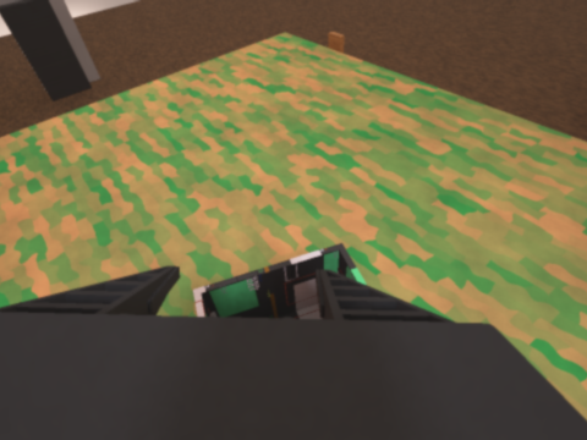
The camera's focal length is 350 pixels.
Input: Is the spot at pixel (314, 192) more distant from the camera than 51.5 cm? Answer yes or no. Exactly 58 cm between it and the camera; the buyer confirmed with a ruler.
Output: yes
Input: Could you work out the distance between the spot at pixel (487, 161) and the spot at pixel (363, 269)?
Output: 32.8 cm
